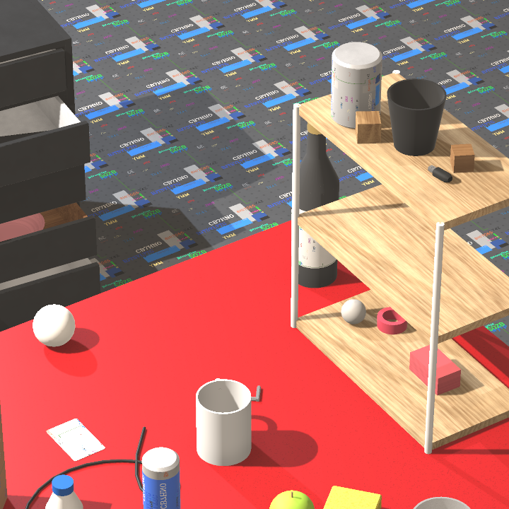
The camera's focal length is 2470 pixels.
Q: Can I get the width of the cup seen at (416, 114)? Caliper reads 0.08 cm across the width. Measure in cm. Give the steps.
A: 0.08 cm can't be right, so I'll go by the picture.
Distance ≈ 357.8 cm
Opposite edges: (390, 111), (440, 122)
Size in the image = √((440 − 390)² + (122 − 111)²) = 51 px
True size = distance × size in the image / focal length = 357.8 × 51 / 2470 = 7.4 cm
